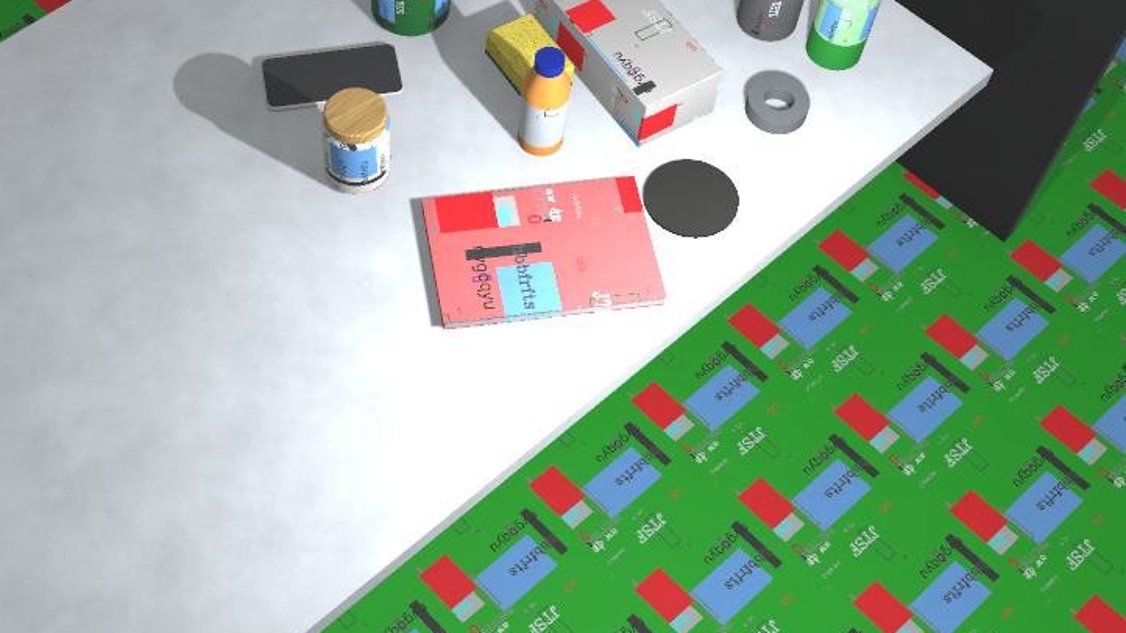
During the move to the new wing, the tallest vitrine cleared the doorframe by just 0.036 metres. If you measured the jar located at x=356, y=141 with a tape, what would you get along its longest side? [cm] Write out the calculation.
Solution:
Distance ~ 157.9 cm
Endpoints: (355, 88), (355, 192)
Apparent size = 192 - 88 = 104 px
Focal length ~ 1570 px
Physical size = distance * apparent size / focal length = 157.9 * 104 / 1570 = 10.5 cm
